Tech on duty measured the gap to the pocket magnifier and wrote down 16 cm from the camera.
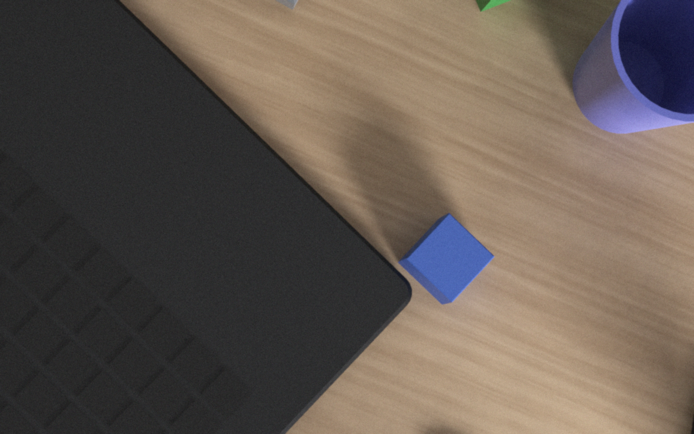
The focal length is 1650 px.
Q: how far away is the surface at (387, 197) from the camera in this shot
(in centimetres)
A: 75.3
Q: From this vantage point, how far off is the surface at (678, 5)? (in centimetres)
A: 71.1
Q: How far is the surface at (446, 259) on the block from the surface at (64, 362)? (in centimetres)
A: 17.3
